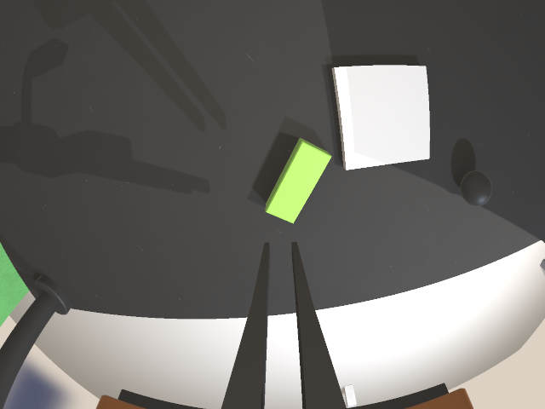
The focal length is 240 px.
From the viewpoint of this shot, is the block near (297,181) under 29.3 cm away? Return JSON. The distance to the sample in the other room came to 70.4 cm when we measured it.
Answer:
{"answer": true}
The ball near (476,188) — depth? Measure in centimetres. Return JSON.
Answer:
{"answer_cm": 18.7}
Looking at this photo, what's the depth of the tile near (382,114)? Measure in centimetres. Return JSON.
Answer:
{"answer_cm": 18.4}
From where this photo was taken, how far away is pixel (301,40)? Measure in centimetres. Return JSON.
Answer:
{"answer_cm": 16.7}
